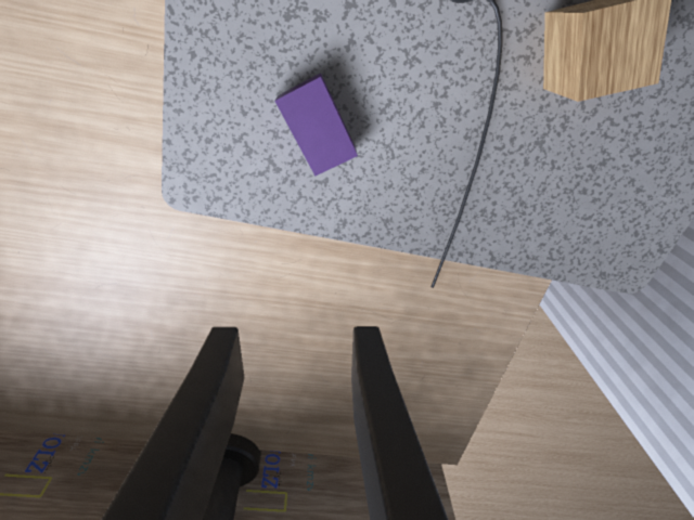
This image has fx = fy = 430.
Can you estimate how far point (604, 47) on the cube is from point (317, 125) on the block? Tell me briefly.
roughly 20.1 cm
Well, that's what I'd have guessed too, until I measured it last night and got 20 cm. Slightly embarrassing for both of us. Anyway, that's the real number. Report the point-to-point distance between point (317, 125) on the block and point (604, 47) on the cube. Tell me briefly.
That's given as 20 cm.
